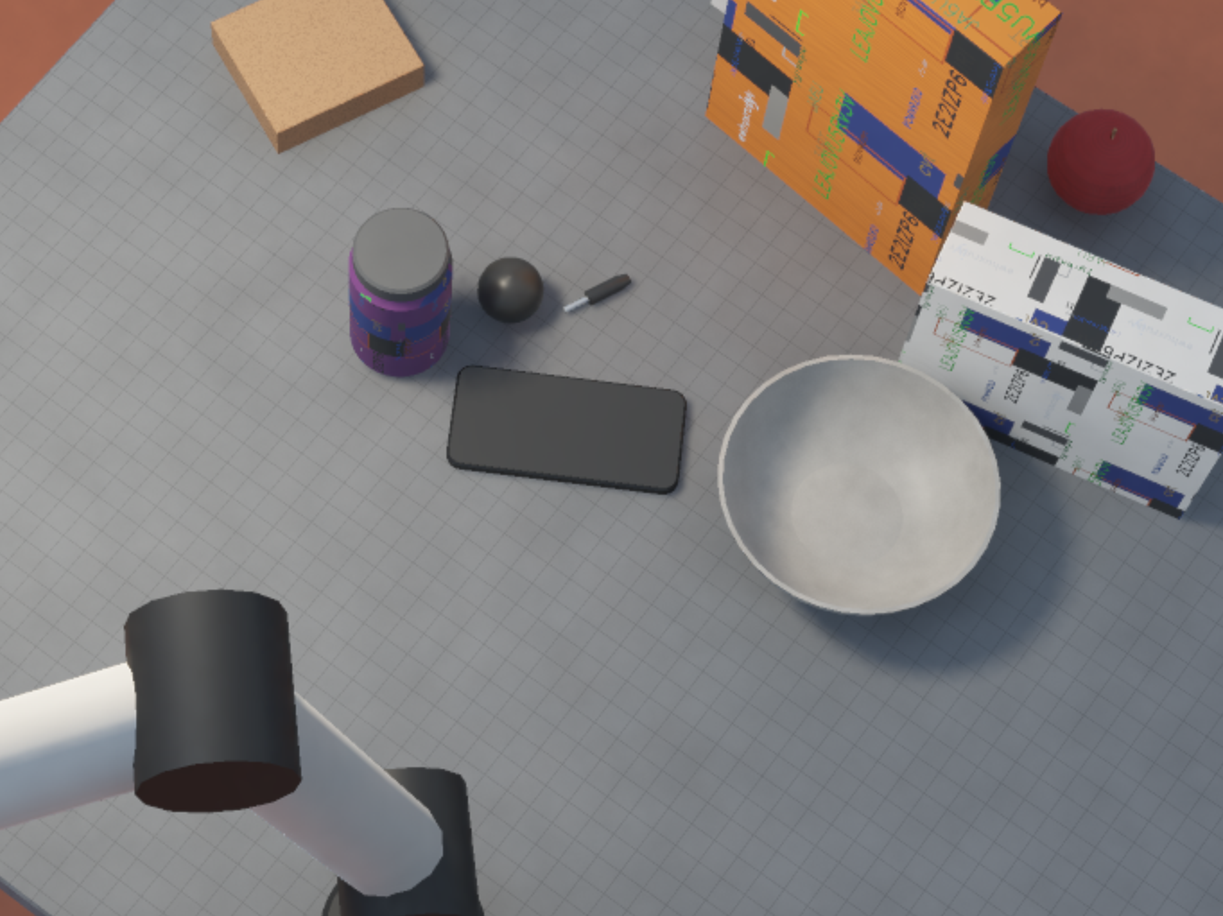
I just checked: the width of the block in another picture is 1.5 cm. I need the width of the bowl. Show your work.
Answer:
Distance from the camera ≈ 187.1 cm
Endpoints: (760, 386), (957, 583)
Size in pixels = √((957 − 760)² + (583 − 386)²) = 279 px
Focal length ≈ 3040 px
Physical size = distance from the camera × size in pixels ÷ focal length = 187.1 × 279 ÷ 3040 = 17.2 cm
